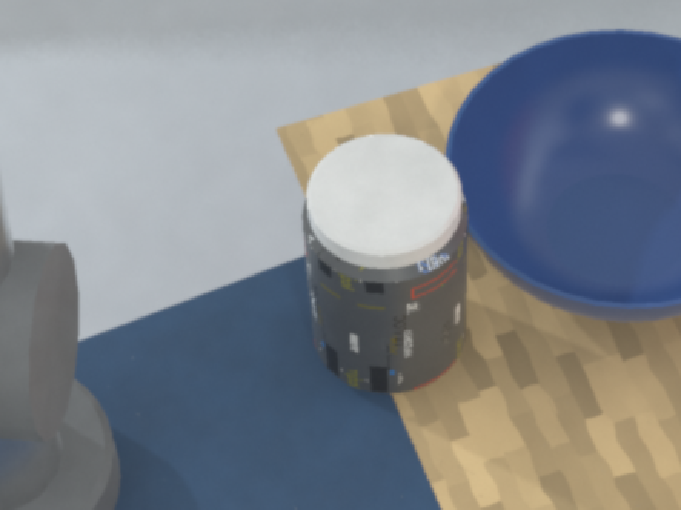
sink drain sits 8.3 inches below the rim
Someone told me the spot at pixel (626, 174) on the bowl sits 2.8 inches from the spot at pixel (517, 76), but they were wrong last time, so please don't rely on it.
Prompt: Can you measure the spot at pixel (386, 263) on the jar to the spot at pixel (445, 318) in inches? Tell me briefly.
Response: Estimated: 2.7 inches.

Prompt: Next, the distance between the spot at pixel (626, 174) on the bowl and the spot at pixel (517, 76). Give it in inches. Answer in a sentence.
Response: It comes to 3.4 inches.

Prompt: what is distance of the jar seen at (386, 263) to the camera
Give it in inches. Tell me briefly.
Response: About 38 inches from the camera.

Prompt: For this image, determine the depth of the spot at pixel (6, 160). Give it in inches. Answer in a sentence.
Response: The depth is 80.6 inches.

